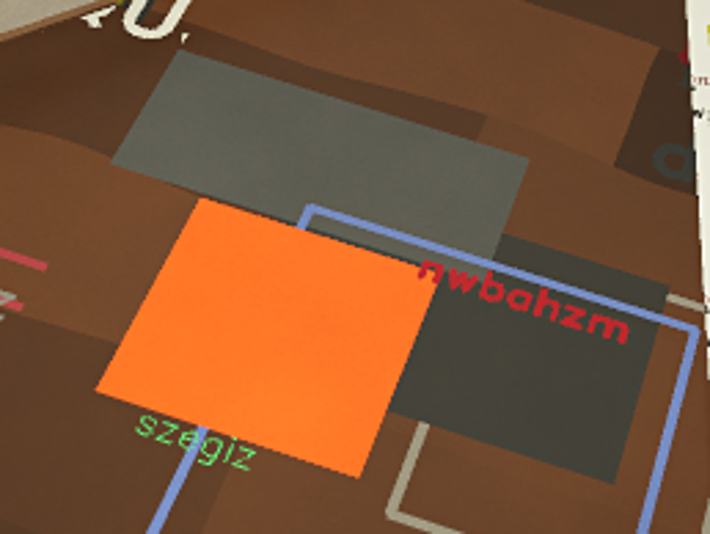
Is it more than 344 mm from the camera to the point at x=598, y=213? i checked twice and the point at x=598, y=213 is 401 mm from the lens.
yes
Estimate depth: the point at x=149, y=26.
432 mm.
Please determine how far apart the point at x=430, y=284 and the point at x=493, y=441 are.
48 mm
